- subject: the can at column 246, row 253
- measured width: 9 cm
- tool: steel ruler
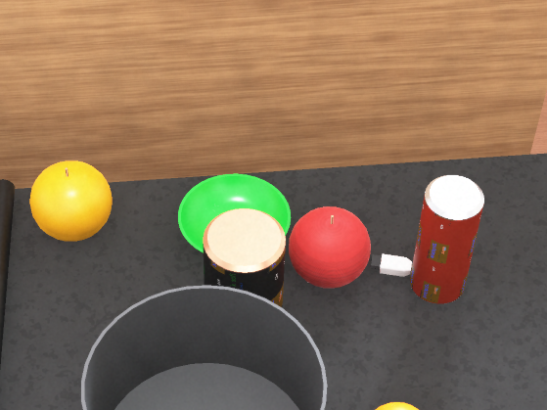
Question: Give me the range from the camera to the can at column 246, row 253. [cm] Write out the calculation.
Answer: Real span = 9.0 cm (as stated)
Endpoints: (204, 255), (284, 259)
Apparent span = sqrt((284 - 204)^2 + (259 - 255)^2) = 80 px
Focal length ≈ 1290 px
Depth = focal length * real span / apparent span = 1290 * 9.0 / 80 = 145.1 cm
